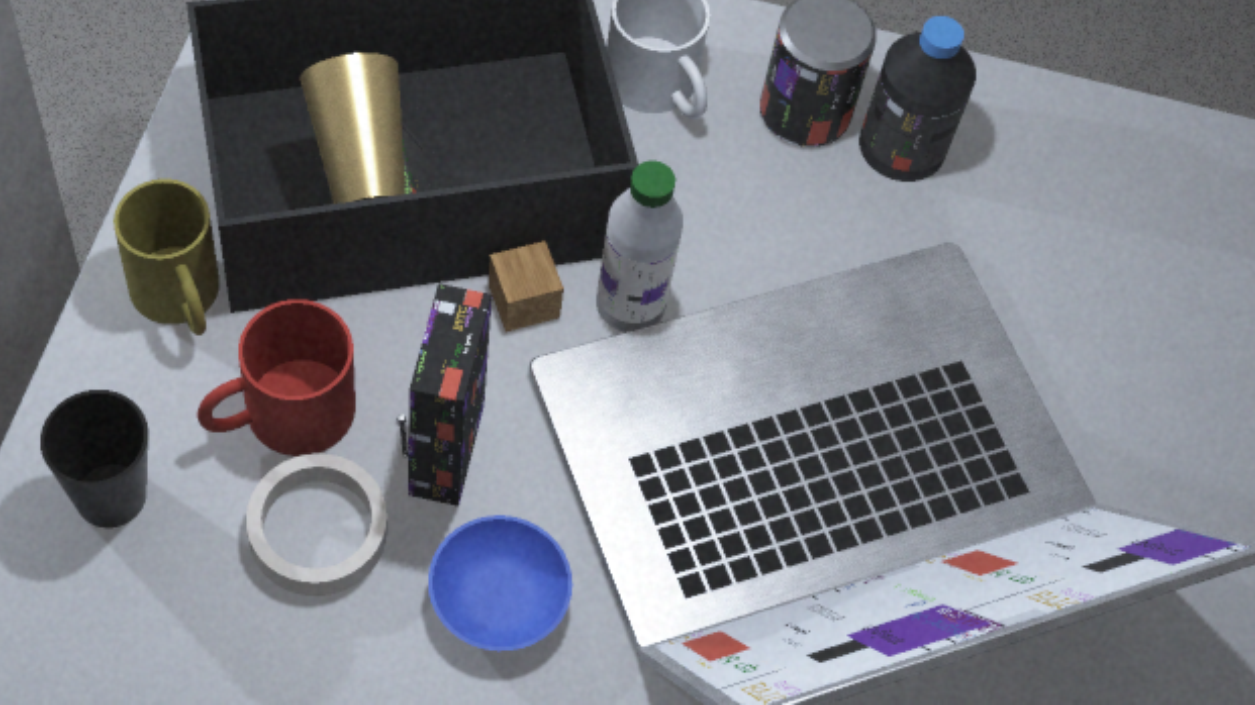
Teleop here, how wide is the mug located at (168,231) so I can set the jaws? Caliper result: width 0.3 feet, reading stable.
Edge to edge, the mug located at (168,231) spans 0.3 feet.
